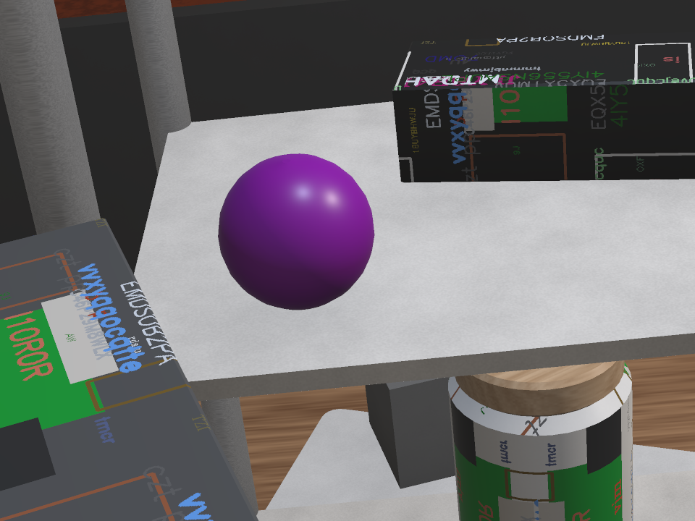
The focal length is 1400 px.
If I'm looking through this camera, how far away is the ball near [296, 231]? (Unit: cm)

39.6 centimeters

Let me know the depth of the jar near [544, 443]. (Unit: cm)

50.6 centimeters

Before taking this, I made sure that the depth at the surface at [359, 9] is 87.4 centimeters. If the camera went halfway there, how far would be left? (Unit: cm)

43.7 centimeters

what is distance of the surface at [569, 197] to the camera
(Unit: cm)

47.1 centimeters

